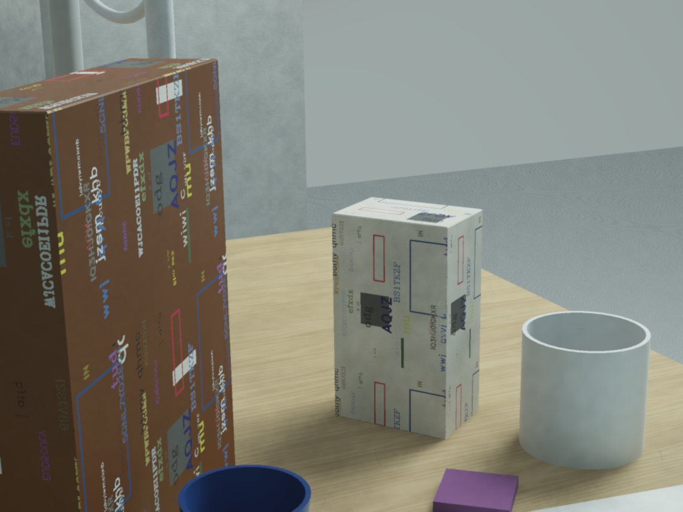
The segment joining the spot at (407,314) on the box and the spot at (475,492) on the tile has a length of 5.9 inches.
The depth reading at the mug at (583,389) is 31.2 inches.
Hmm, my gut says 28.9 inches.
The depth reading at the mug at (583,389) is 31.2 inches.
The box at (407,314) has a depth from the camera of 33.4 inches.
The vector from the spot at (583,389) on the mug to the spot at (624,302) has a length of 119.6 inches.
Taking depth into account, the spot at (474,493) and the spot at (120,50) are 90.5 inches apart.
